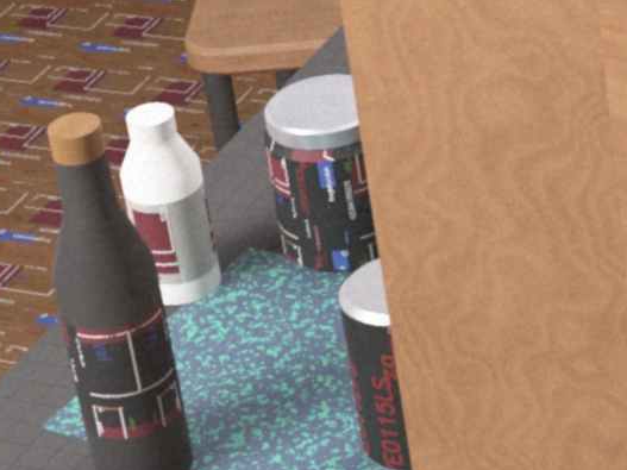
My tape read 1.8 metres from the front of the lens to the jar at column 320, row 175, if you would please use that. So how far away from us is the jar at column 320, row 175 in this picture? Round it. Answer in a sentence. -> That's 1.8 metres.
